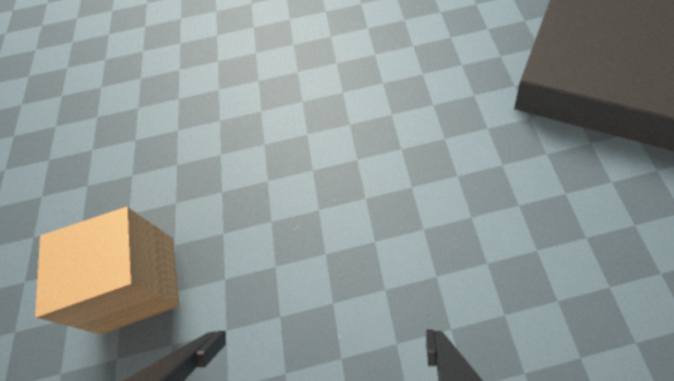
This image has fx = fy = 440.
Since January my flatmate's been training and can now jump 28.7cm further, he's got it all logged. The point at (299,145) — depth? About 21.8cm
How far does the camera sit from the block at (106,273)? About 16.9cm
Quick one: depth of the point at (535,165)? About 18.4cm
